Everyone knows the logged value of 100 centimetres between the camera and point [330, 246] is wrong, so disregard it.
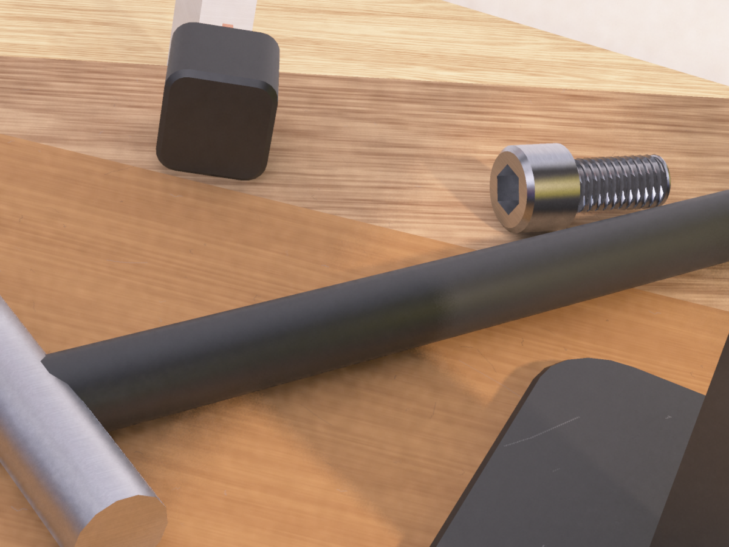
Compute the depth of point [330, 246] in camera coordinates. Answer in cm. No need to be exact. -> Depth: 59 centimetres.
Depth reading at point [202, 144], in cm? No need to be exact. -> That's 61 centimetres.
